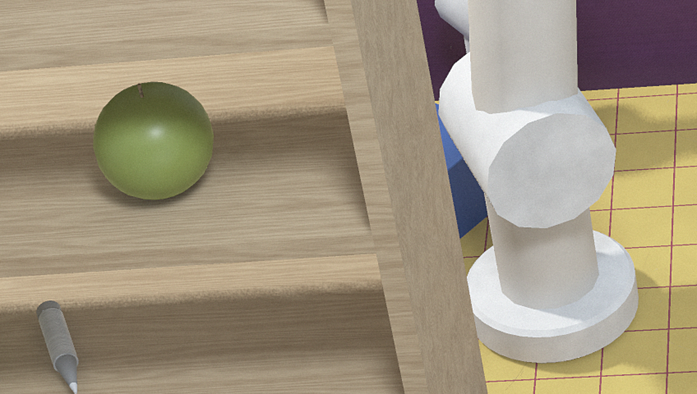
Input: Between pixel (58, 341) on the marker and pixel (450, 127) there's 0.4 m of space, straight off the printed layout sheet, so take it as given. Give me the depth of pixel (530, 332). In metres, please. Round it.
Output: Approx. 2.5 m
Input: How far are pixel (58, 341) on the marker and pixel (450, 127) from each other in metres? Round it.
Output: 0.4 m
